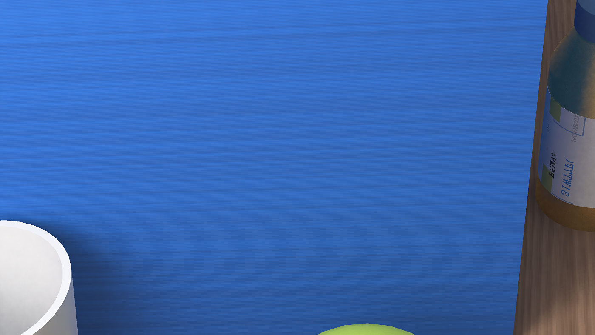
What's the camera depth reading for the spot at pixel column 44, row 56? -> 37.6 centimeters
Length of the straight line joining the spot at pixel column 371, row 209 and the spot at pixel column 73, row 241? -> 11.5 centimeters
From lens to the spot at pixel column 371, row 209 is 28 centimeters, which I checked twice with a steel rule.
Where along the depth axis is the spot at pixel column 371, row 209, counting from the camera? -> 28 centimeters
